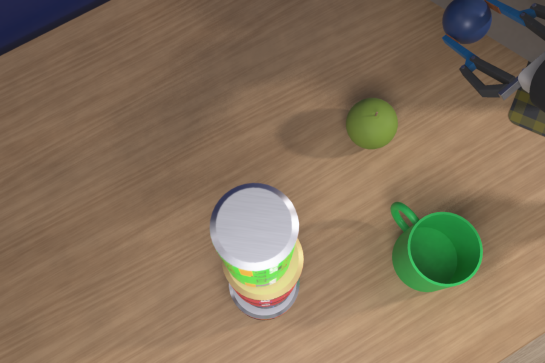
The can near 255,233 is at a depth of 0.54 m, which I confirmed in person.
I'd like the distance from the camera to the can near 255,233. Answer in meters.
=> 0.54 m
